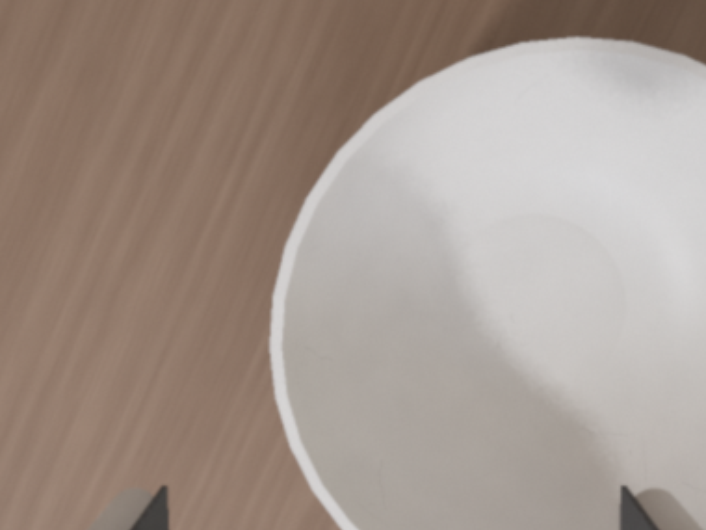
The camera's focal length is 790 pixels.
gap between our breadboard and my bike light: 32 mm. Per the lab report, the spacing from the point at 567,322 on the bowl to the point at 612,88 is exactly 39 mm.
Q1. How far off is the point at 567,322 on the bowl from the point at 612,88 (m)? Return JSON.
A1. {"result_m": 0.039}

